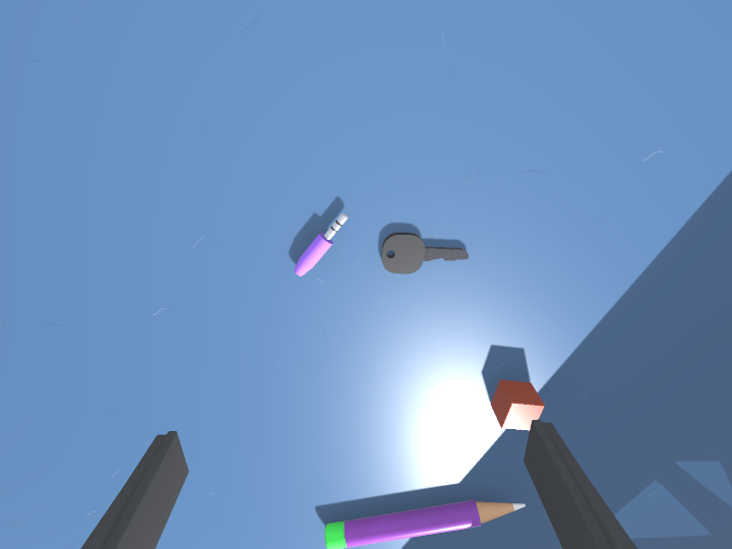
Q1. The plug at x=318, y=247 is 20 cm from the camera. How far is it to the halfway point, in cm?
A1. Going by the figure you gave, it's 10 cm.

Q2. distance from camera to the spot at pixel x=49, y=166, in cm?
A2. Along the camera's viewing axis, the spot at pixel x=49, y=166 is 18.6 cm out.

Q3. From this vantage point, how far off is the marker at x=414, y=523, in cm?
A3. The distance between the lens and the marker at x=414, y=523 is 29.1 cm.

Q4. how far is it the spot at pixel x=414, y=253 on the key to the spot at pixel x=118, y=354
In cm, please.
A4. The direct distance between the spot at pixel x=414, y=253 on the key and the spot at pixel x=118, y=354 works out to 18.2 cm.

